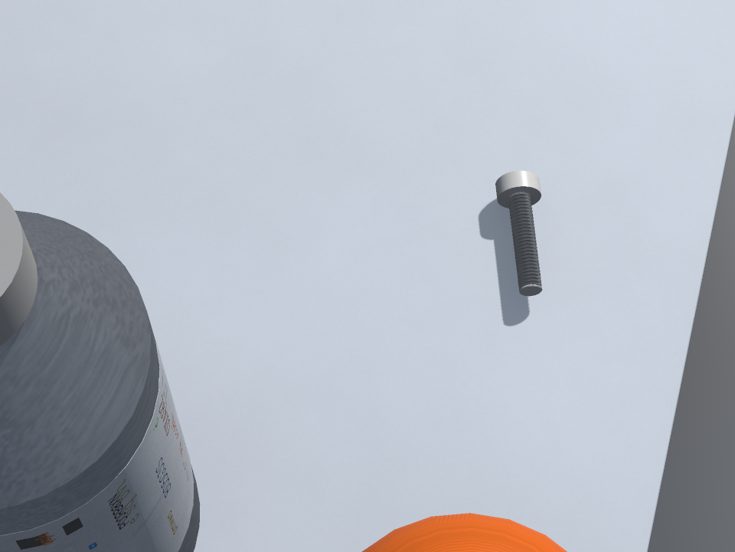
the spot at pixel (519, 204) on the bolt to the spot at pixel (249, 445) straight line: 9.2 cm
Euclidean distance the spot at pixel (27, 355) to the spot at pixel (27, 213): 4.4 cm
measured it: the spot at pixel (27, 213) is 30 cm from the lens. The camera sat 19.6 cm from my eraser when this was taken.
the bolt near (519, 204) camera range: 39.2 cm
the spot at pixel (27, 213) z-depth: 30 cm
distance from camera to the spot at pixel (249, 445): 37.3 cm
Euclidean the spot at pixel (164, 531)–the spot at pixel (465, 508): 7.1 cm
